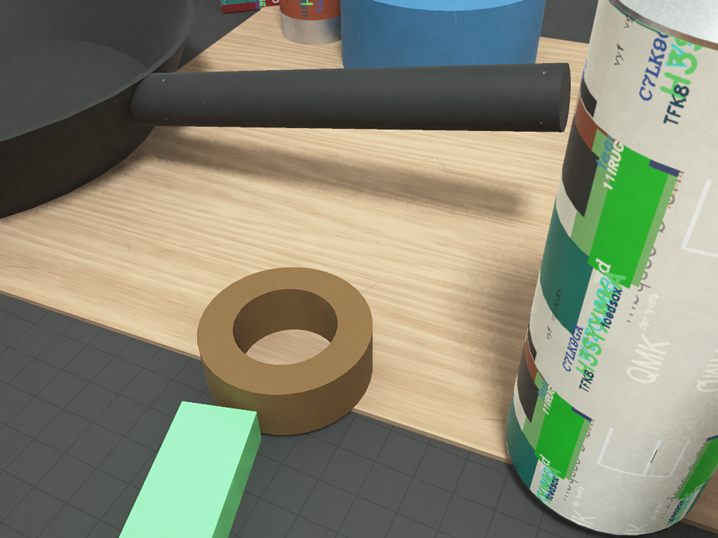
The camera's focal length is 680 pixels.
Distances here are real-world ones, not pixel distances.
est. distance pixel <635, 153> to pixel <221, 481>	128 mm
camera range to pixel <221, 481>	177 mm
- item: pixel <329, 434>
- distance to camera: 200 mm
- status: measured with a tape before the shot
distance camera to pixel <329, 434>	200 mm
